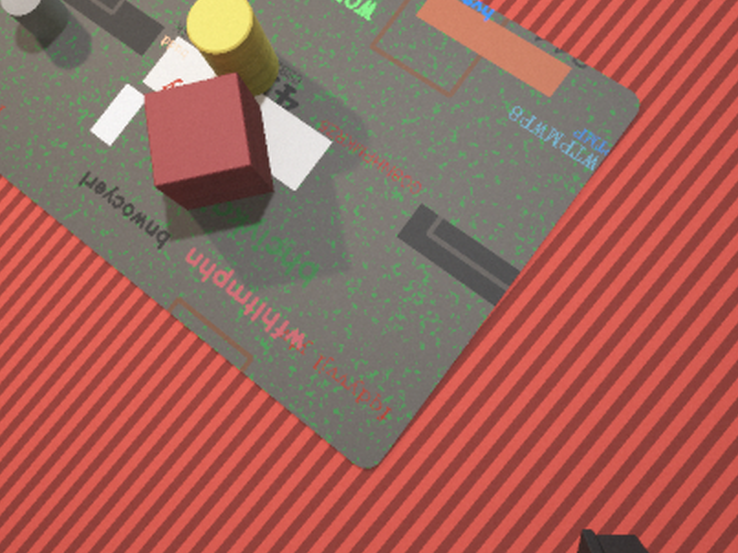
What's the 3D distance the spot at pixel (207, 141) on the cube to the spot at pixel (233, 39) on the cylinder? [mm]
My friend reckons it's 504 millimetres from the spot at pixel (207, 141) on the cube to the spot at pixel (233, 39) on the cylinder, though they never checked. 51 millimetres
